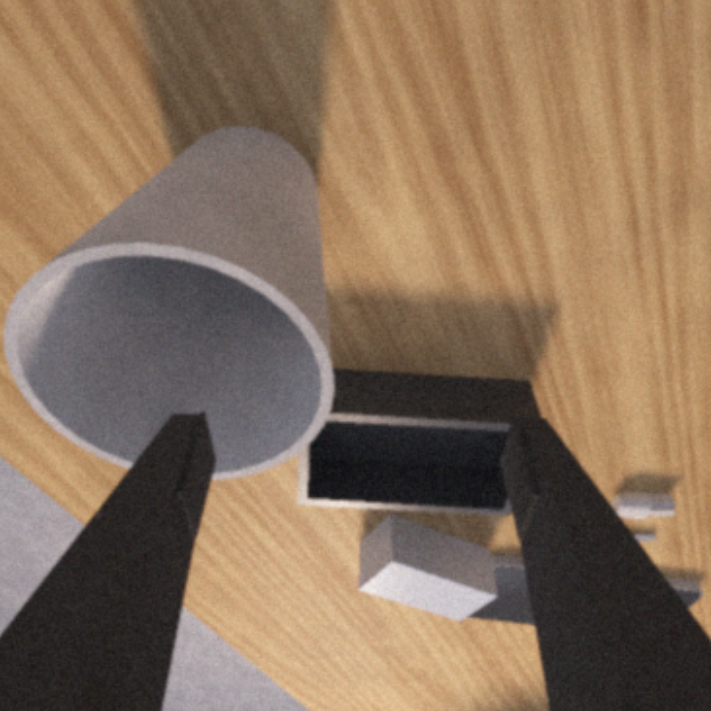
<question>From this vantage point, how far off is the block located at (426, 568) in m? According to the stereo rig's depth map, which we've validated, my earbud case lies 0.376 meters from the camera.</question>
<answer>0.353</answer>
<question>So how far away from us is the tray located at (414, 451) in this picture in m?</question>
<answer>0.321</answer>
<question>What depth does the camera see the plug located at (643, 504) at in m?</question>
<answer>0.337</answer>
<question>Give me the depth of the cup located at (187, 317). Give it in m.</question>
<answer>0.202</answer>
